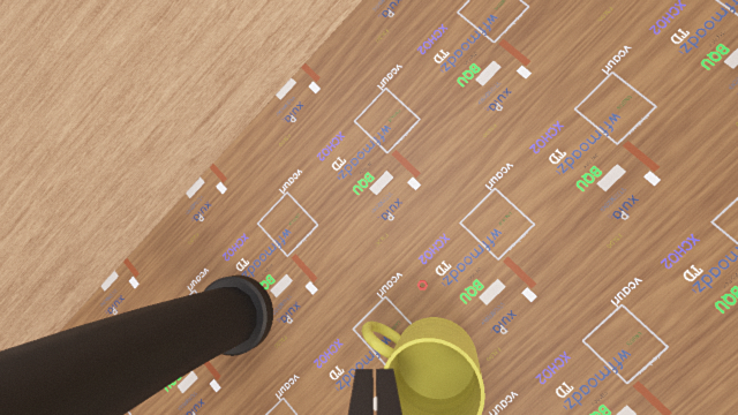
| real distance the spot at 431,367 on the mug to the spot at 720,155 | 35 cm |
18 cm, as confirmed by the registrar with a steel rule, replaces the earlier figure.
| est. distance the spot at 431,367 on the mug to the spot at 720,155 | 18 cm |
